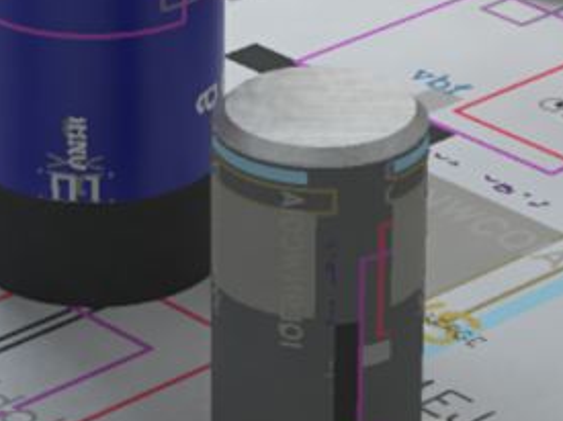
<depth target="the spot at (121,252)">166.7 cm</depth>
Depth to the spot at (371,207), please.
Around 148 cm.

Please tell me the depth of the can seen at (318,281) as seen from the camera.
Around 148.8 cm.

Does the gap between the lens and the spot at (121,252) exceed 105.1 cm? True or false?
True.

